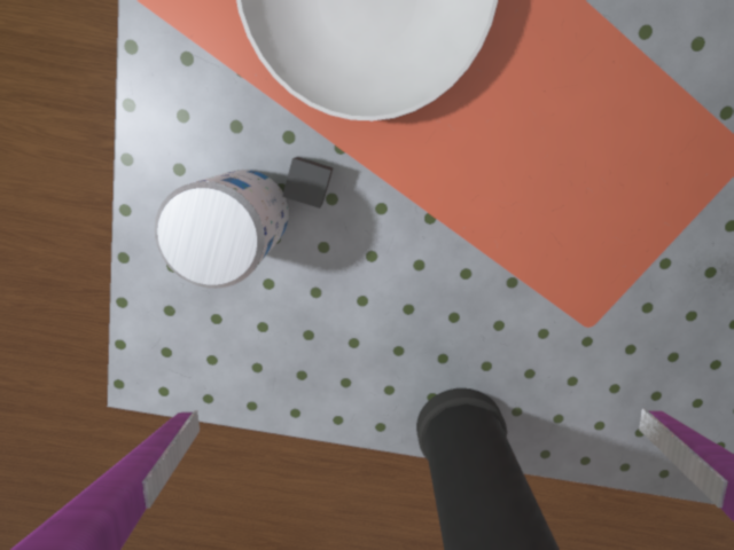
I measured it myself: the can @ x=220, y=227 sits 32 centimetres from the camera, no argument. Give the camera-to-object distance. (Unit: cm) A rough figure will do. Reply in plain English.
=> The depth is 32 centimetres.
